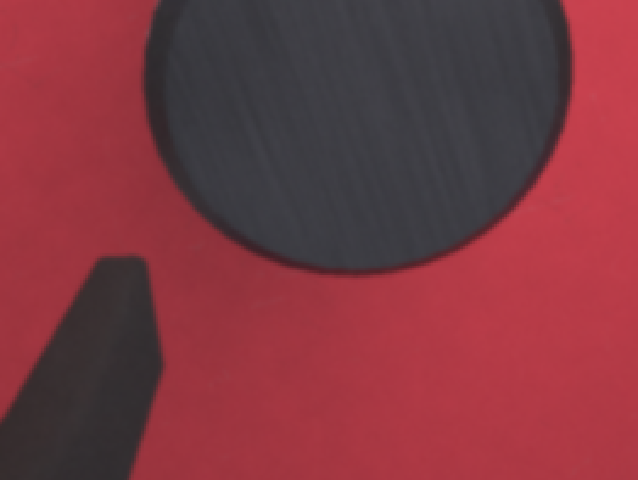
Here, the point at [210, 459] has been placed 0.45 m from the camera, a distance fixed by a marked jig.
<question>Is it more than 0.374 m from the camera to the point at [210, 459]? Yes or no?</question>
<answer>Yes</answer>
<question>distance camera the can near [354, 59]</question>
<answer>Approximately 0.203 m</answer>
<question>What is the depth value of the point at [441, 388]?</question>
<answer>Approximately 0.438 m</answer>
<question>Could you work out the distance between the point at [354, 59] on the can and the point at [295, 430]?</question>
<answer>Approximately 0.273 m</answer>
